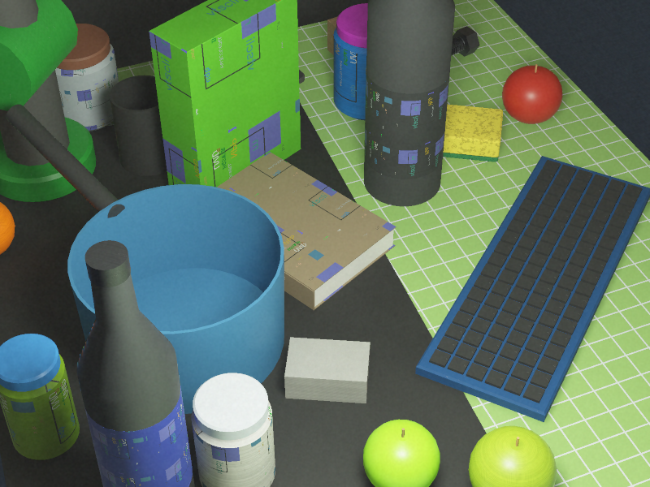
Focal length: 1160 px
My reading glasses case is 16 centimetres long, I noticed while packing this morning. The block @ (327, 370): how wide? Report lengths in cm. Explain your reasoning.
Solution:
Depth ≈ 108.6 cm
Opposite edges: (286, 367), (368, 372)
Size in pixels = √((368 − 286)² + (372 − 367)²) = 82 px
Real size = depth × size in pixels / focal length = 108.6 × 82 / 1160 = 7.7 cm
